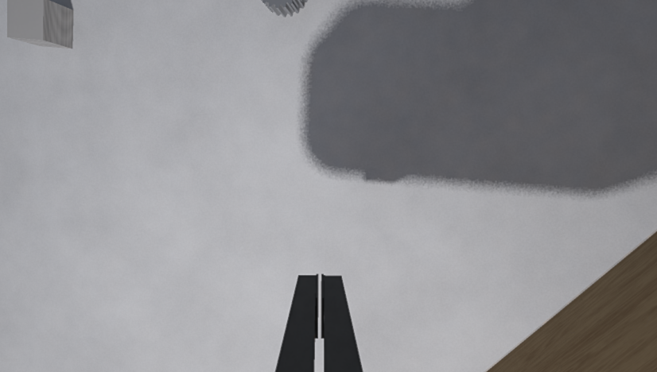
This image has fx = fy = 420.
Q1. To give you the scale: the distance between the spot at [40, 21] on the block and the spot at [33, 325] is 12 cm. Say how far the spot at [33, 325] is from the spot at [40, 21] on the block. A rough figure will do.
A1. 12 cm.

